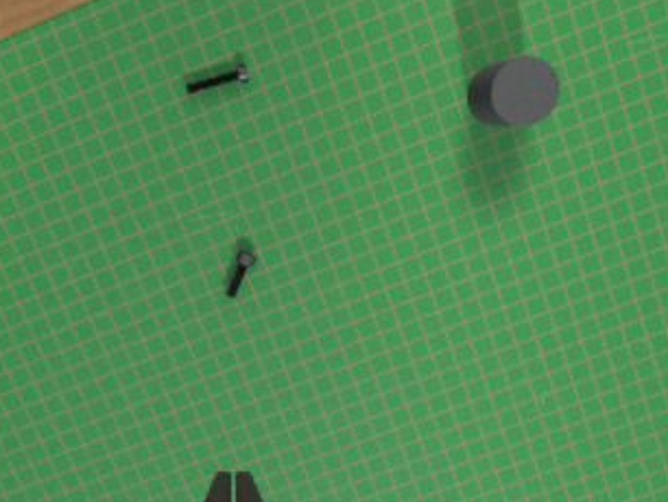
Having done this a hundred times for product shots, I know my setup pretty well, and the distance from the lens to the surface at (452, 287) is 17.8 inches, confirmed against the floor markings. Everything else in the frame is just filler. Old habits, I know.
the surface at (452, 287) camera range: 17.8 inches
